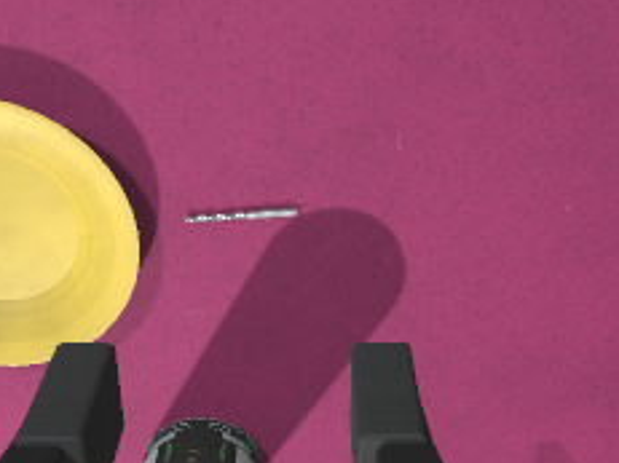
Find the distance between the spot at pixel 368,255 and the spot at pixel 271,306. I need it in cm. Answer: About 5.8cm, straight-line.
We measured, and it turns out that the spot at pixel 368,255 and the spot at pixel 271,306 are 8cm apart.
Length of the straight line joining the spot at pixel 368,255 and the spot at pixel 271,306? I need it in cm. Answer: Based on your figure, 8cm.
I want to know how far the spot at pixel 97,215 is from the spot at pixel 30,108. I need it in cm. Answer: Straight line: 8.1cm.
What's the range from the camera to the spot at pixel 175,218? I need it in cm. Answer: Depth: 60.9cm.
